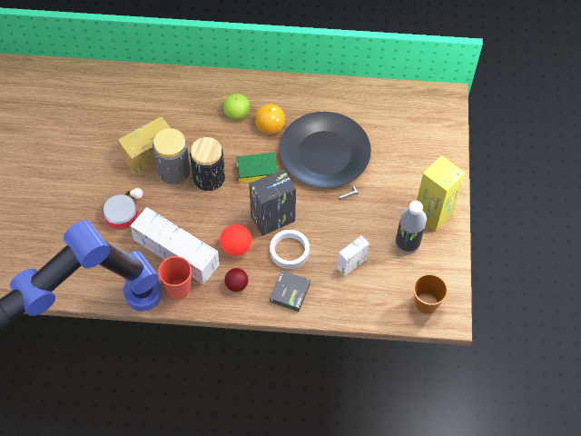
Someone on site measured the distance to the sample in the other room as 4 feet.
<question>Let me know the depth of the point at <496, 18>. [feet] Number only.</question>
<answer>12.6</answer>
